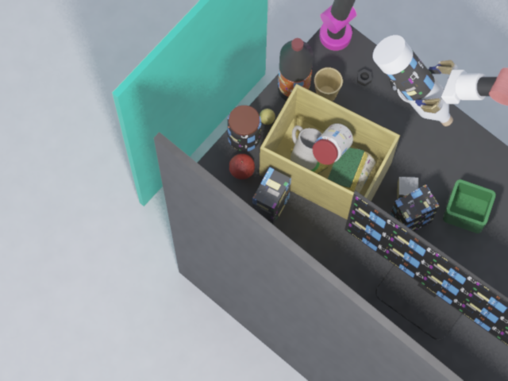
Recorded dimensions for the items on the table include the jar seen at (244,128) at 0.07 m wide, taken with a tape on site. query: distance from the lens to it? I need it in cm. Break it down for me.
Actual size = 7.0 cm, as given
Edges: (228, 128), (260, 128)
Size in pixels = 260 − 228 = 32 px
Focal length ≈ 1410 px
Distance = focal length × actual size ÷ size in pixels = 1410 × 7.0 ÷ 32 = 308.4 cm
